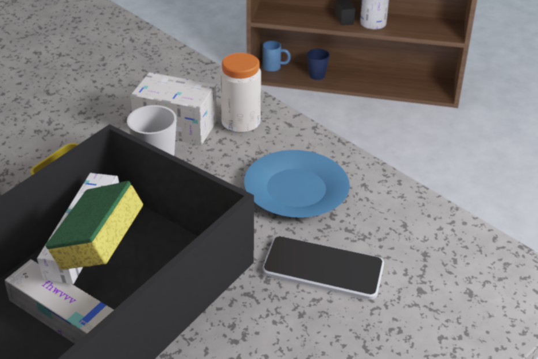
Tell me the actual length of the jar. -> 13.2 cm
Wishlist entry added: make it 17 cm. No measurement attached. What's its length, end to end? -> 13.2 cm
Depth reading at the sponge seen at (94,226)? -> 93 cm
